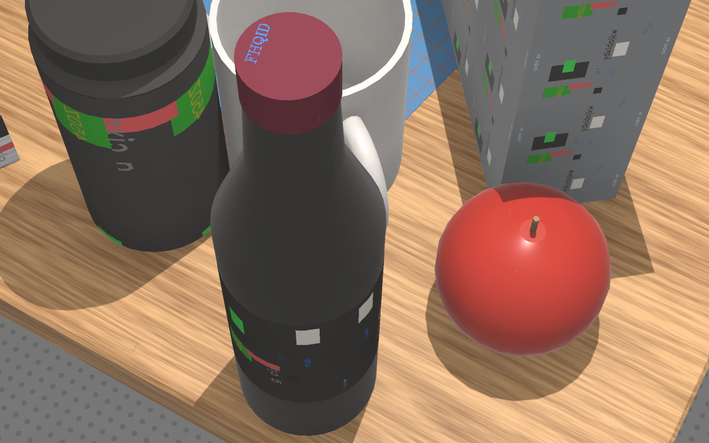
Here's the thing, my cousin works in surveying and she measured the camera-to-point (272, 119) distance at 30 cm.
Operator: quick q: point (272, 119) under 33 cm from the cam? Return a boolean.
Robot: true
